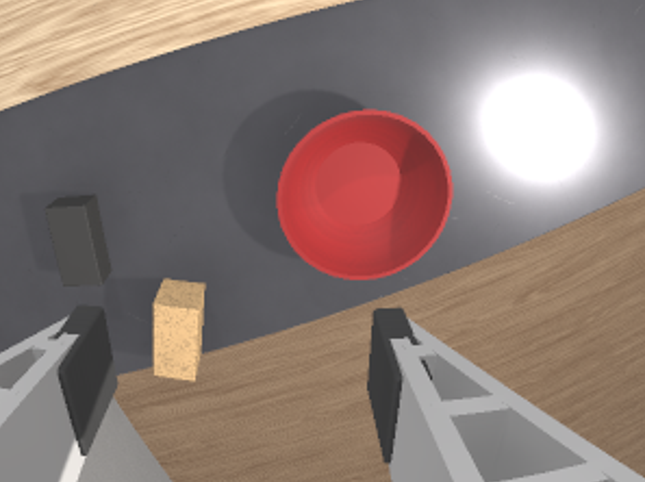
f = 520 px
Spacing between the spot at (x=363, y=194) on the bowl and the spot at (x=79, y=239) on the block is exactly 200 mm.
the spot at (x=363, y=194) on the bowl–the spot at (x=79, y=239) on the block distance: 200 mm
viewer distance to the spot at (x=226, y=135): 337 mm
